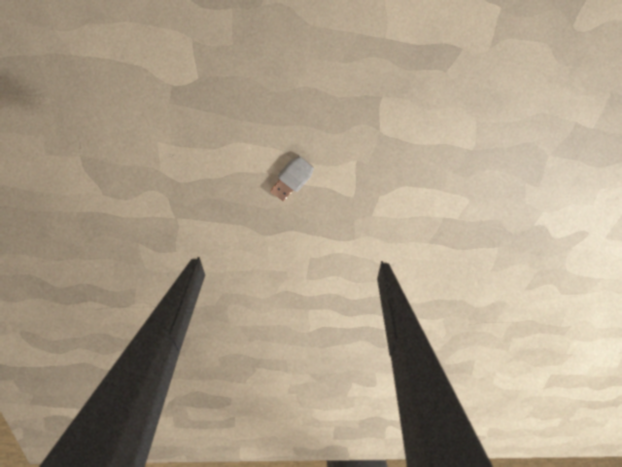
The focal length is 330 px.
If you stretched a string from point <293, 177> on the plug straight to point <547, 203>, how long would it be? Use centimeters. They're about 20.4 centimetres apart.
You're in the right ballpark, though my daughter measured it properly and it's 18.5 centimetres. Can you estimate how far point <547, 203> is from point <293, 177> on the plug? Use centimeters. It comes to 18.5 centimetres.
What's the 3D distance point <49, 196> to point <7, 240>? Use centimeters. It comes to 5 centimetres.
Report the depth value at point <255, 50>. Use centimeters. 17.6 centimetres from the camera.
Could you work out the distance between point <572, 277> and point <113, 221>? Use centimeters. It comes to 35.8 centimetres.
